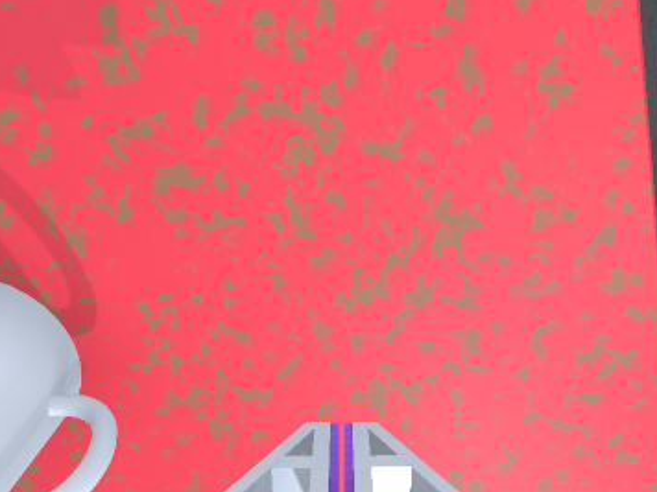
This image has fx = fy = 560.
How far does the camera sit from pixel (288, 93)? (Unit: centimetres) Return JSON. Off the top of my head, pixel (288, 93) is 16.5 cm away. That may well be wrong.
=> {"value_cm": 22.7}
